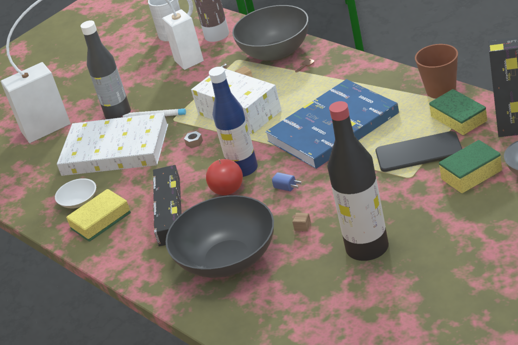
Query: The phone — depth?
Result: Somewhere near 2.18 meters.
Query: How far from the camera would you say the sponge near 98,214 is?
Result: Estimated at 2.21 meters.
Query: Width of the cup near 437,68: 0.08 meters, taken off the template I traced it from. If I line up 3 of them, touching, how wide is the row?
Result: It works out to 0.24 meters.
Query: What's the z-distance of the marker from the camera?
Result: It's 2.62 meters away.
